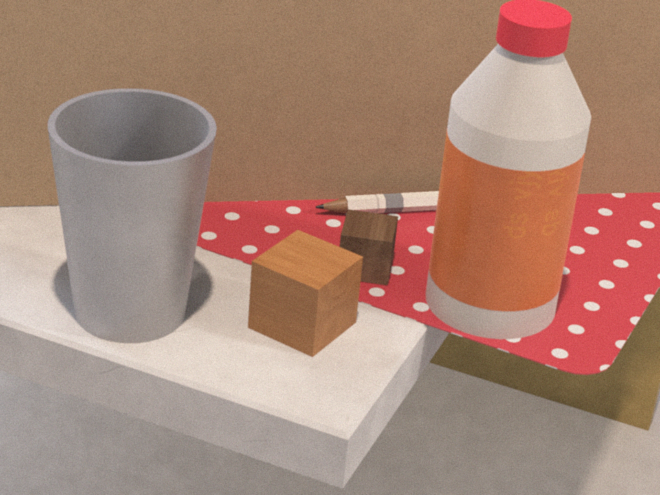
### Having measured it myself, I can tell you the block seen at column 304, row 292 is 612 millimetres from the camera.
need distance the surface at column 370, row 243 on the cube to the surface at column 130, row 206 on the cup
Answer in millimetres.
124 millimetres

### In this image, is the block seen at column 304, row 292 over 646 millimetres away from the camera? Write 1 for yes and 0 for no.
0

